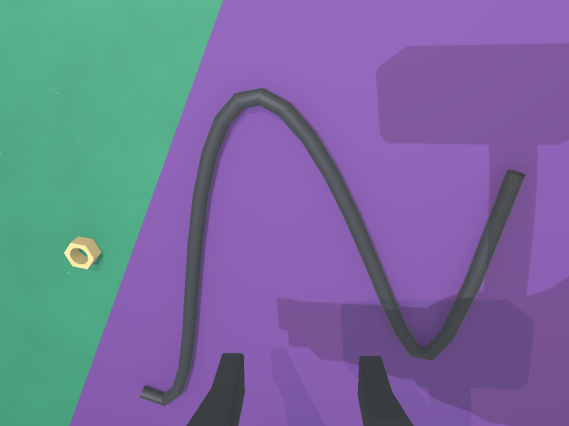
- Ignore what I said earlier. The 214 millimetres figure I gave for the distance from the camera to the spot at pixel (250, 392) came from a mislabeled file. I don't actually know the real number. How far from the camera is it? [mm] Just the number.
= 239
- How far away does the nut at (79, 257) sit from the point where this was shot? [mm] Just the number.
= 215
